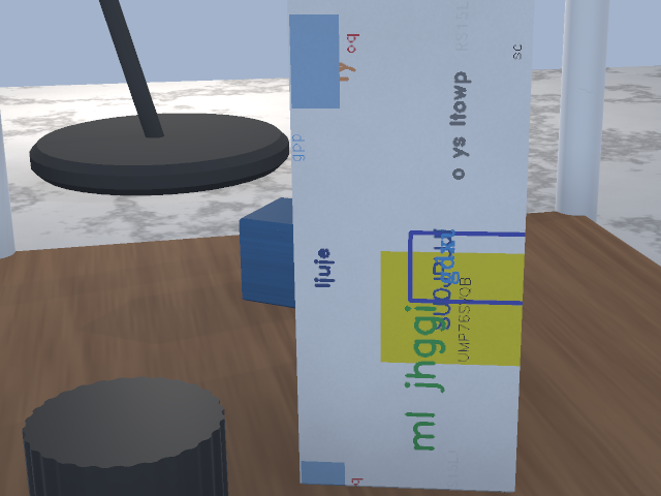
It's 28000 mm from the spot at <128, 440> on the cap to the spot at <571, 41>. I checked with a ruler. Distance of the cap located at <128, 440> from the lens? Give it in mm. About 280 mm.
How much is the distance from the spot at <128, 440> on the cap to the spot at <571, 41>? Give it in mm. That 28000 mm doesn't fit this picture. I'd estimate 336 mm.
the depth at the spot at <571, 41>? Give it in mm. About 534 mm.
